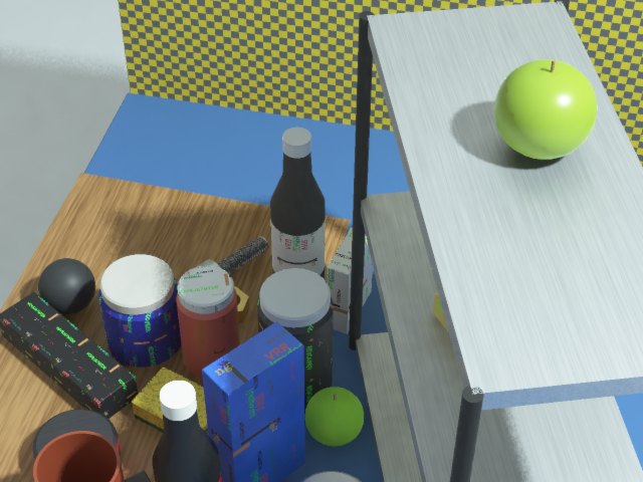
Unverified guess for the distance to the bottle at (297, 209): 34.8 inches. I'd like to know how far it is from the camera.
51 inches.
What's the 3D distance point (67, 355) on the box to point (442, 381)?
18.1 inches.
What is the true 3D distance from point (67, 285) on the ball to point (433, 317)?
18.3 inches.
